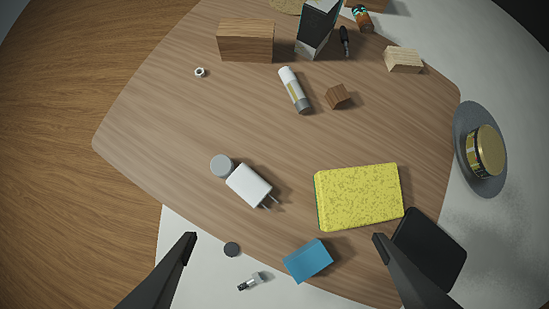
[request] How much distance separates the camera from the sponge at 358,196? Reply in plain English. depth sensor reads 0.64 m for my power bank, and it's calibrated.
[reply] Approximately 0.23 m.
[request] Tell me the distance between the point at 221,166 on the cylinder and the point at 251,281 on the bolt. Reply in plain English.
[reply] roughly 0.13 m
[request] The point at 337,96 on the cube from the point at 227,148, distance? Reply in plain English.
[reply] Straight line: 0.15 m.
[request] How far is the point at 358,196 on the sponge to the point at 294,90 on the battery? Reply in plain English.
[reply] I get 0.14 m.
